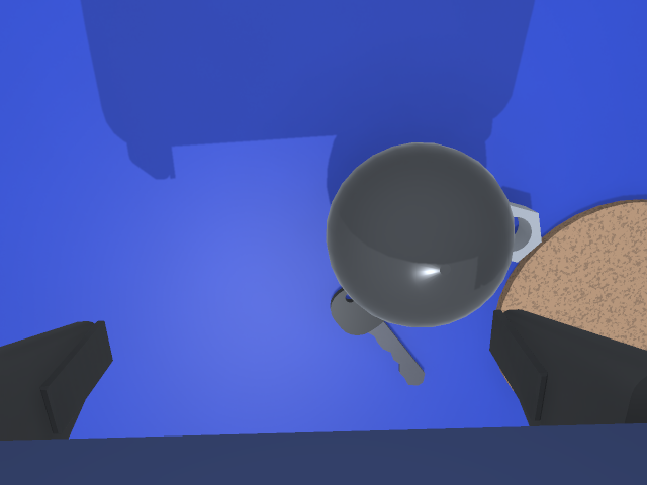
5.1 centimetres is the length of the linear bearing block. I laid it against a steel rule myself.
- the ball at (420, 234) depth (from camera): 12 centimetres.
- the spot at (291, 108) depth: 16 centimetres.
